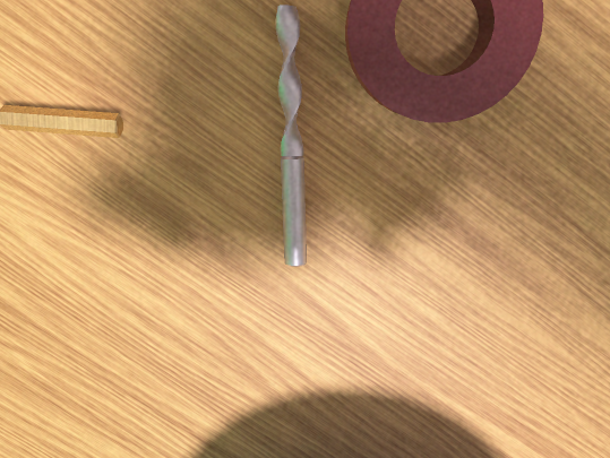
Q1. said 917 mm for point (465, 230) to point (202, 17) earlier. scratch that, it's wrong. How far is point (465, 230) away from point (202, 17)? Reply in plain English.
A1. From point (465, 230) to point (202, 17) it is 128 mm.

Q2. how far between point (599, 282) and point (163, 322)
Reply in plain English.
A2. Point (599, 282) and point (163, 322) are 177 mm apart.

